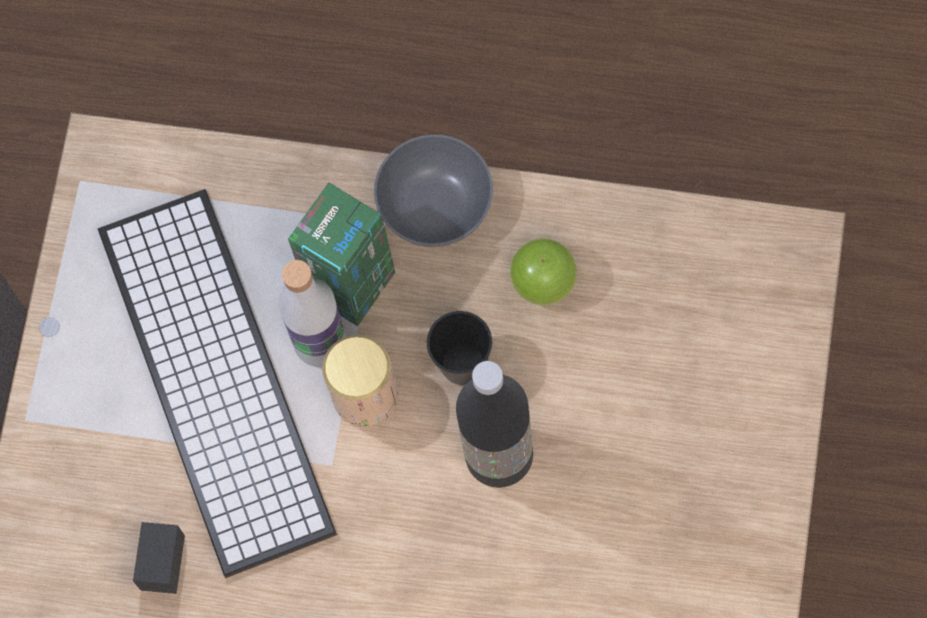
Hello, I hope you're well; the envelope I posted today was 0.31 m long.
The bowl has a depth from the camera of 2.9 m.
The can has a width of 0.07 m.
